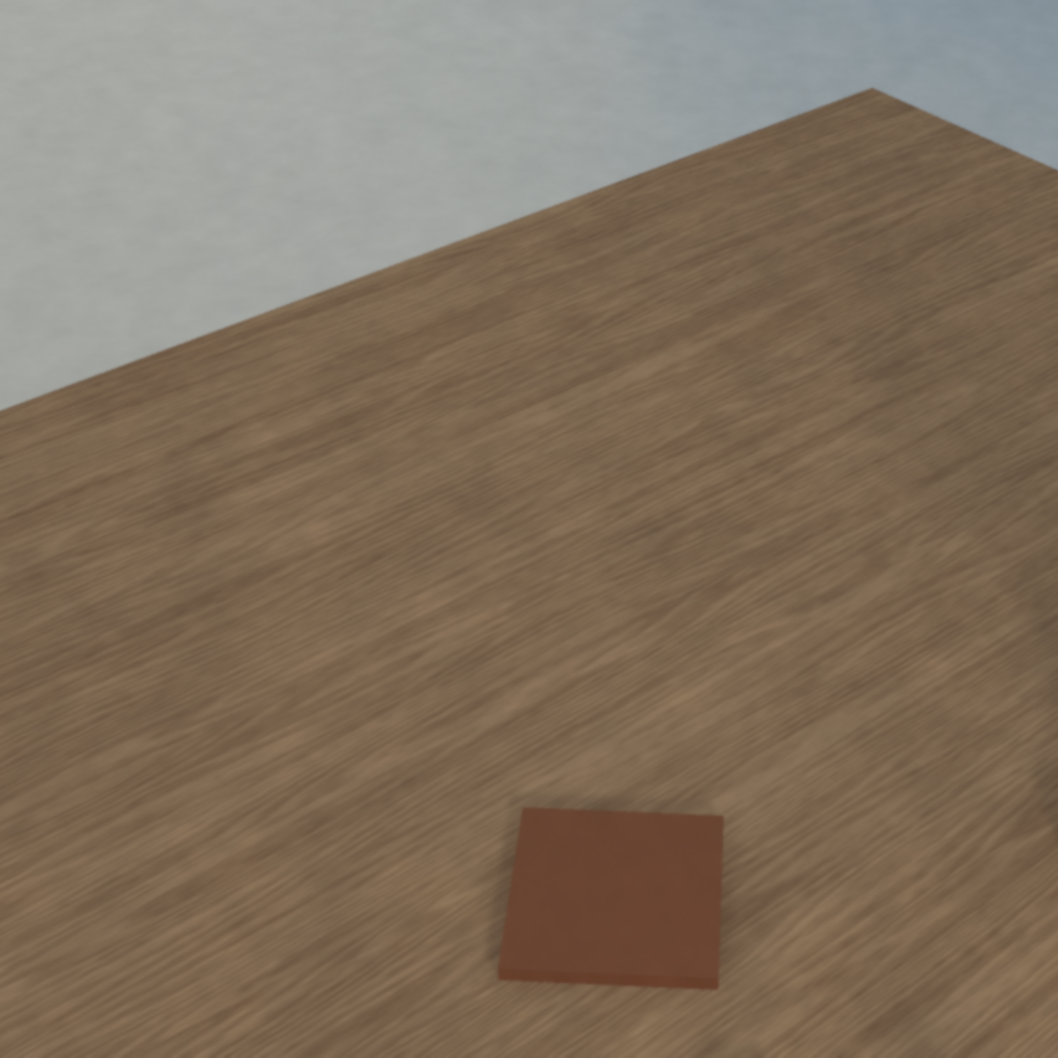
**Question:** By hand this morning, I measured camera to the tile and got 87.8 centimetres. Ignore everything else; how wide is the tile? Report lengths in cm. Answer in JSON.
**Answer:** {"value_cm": 10.4}

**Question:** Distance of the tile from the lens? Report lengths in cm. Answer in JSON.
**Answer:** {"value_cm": 87.8}

